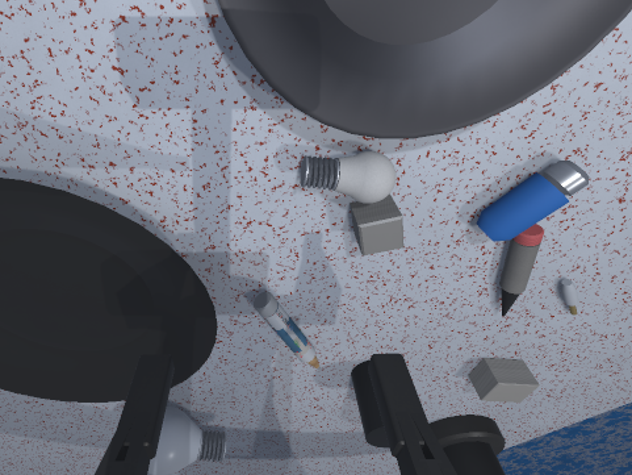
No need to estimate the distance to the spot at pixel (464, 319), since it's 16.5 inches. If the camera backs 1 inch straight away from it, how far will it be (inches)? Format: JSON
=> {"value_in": 17.5}
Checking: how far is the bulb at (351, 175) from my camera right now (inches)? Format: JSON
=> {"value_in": 9.4}
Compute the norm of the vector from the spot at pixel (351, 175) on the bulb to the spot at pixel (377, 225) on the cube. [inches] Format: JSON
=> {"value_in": 1.9}
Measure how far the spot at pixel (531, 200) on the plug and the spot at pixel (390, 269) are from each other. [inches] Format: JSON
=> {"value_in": 4.9}
